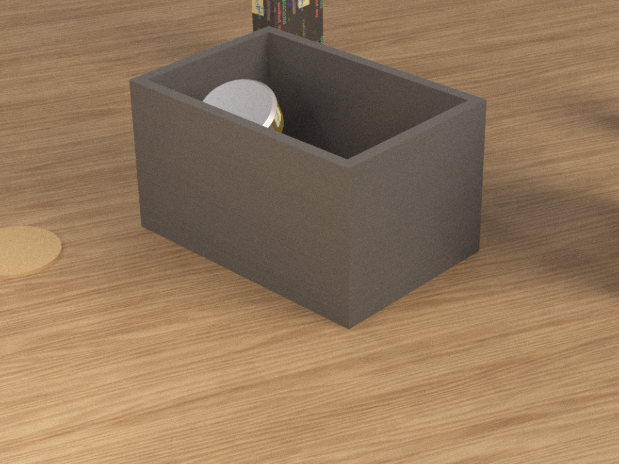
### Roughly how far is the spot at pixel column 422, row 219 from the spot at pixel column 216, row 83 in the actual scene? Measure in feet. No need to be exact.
1 ft.

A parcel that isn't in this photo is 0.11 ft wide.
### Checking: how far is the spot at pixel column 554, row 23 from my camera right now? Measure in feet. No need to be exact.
7 ft.

